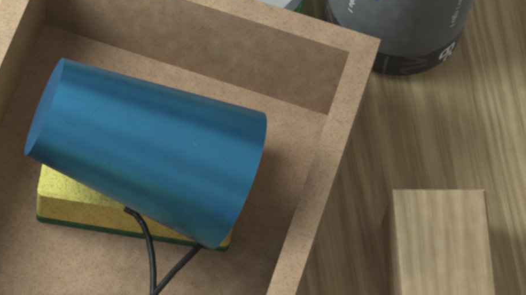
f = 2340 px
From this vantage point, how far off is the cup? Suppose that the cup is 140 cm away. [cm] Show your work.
Depth = 140.0 cm (given)
There's nothing to calculate: the depth is 140.0 cm.
